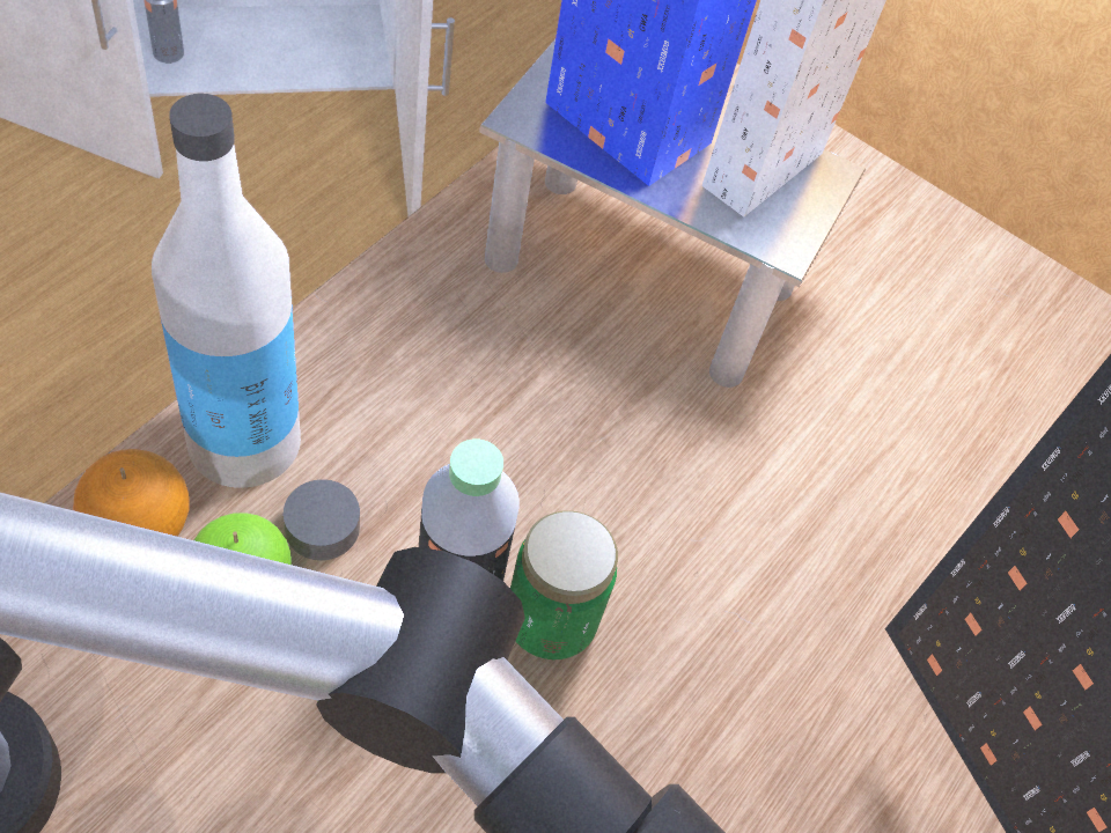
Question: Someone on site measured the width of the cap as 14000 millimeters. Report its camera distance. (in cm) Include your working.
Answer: 14000 millimeters can't be right, so I'll go by the picture.
True size ≈ 4.8 cm
Endpoints: (284, 519), (359, 519)
Size in the image = 359 − 284 = 75 px
Focal length ≈ 1290 px
Distance from the camera = focal length × true size ÷ size in the image = 1290 × 4.8 ÷ 75 = 82.6 cm
